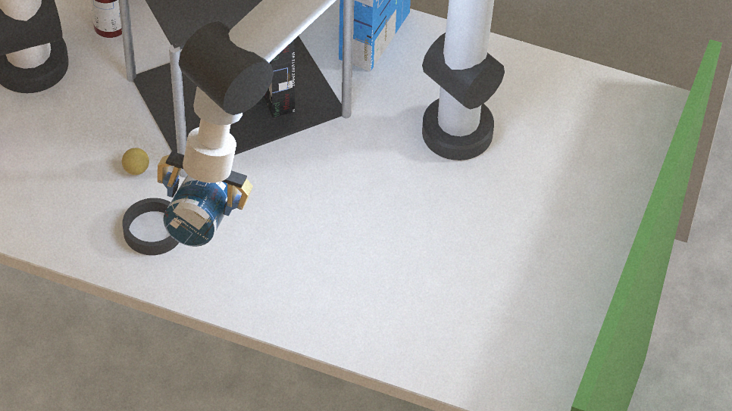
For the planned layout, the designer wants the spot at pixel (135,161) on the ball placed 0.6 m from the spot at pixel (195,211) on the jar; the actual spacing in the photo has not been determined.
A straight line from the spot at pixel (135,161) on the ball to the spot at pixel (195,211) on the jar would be 0.4 m long.
